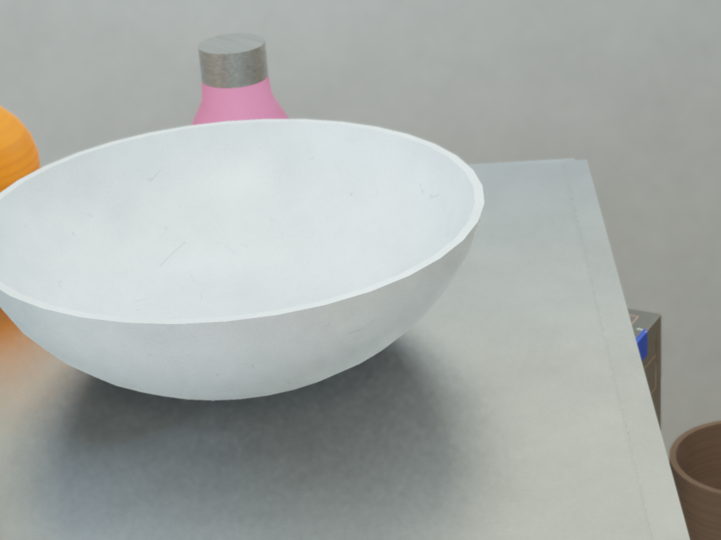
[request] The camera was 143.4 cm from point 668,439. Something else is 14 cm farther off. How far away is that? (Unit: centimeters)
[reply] That comes to 157.4 cm.
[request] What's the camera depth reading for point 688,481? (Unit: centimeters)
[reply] Depth: 92.2 cm.
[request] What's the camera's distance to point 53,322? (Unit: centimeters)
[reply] It's 58.5 cm away.
